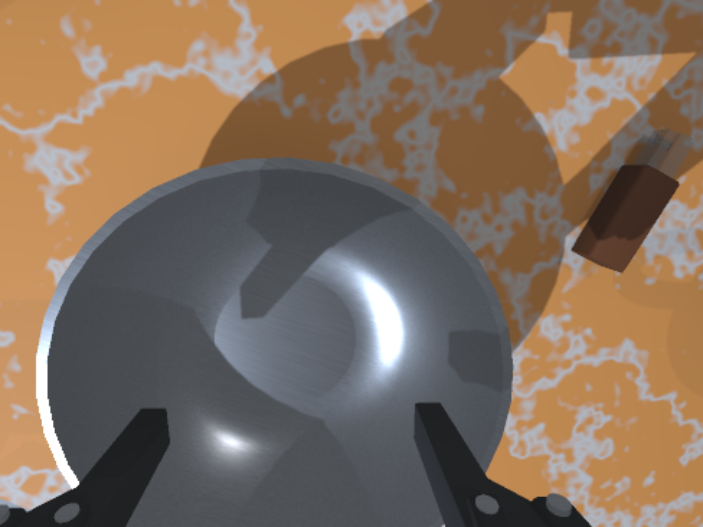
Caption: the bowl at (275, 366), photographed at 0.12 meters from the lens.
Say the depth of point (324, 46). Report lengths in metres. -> 0.1
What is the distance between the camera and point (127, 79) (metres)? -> 0.1
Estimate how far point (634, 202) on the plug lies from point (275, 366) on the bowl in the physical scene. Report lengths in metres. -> 0.11
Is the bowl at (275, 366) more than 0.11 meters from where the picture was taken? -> Yes
